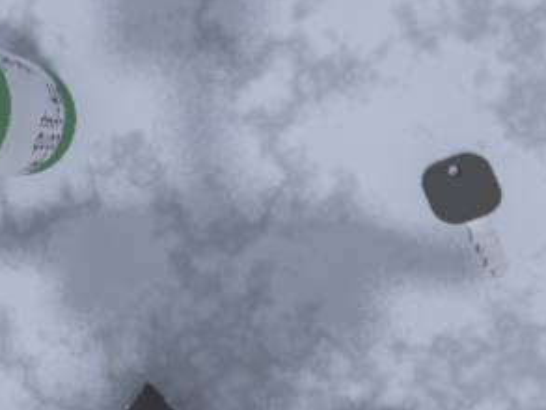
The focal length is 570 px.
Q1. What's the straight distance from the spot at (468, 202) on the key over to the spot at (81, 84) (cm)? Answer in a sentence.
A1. The Euclidean distance from the spot at (468, 202) on the key to the spot at (81, 84) measures 14.9cm.

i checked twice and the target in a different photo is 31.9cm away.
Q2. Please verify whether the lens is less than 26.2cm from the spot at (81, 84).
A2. yes

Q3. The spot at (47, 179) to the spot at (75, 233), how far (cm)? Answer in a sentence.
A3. A string stretched from the spot at (47, 179) to the spot at (75, 233) would measure 2.5cm.

